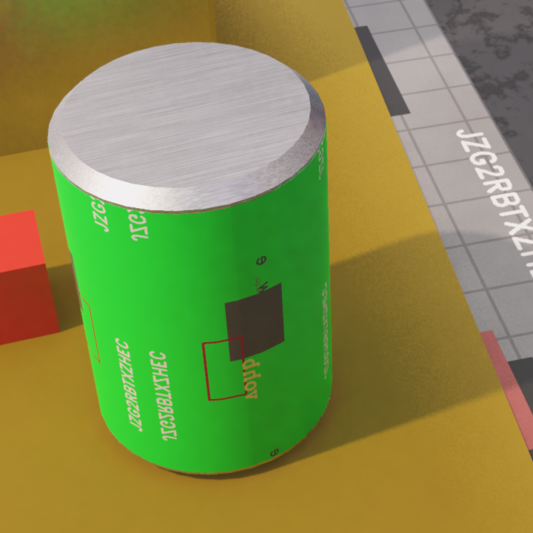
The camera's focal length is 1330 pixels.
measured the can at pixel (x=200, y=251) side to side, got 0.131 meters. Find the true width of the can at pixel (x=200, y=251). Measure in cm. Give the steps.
True size ≈ 13.1 cm (as stated)
Answer: 13.1 cm
